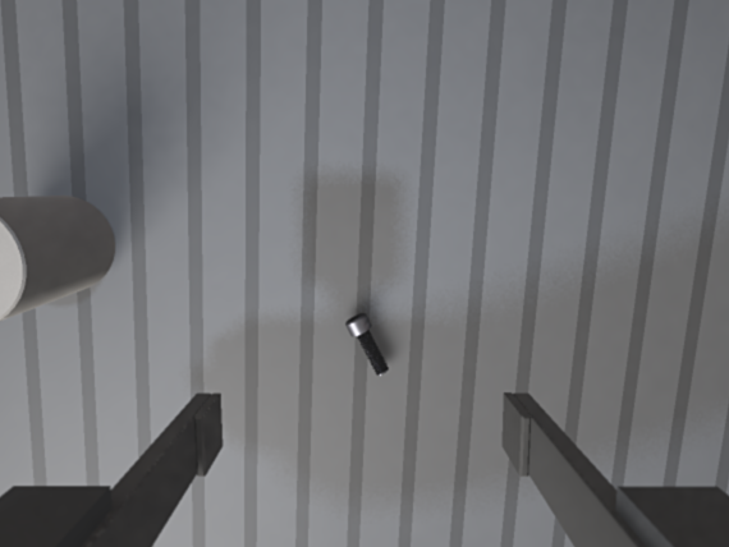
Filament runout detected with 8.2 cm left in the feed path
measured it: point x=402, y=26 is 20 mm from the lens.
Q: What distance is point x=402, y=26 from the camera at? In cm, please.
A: 20 mm can't be right. It looks like about 20.3 cm.
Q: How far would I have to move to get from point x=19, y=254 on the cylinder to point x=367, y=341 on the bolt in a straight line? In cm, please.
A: roughly 12.1 cm
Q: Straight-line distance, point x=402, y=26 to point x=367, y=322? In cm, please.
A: roughly 11.2 cm
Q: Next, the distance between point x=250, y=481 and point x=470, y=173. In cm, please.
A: roughly 15.7 cm
